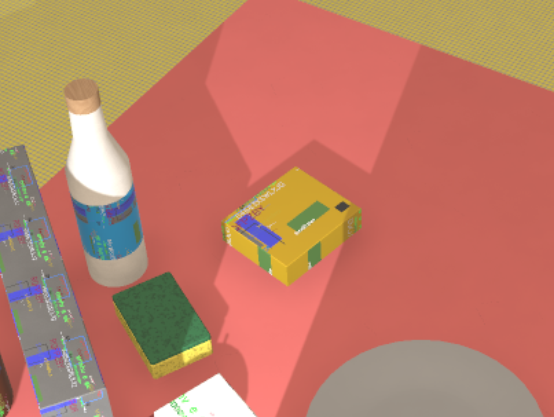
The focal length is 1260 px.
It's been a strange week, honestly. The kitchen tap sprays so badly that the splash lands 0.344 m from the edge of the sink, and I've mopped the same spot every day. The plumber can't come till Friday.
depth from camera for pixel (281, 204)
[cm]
128.9 cm
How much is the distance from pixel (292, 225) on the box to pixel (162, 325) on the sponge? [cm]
17.3 cm
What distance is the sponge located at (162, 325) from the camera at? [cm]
118.8 cm
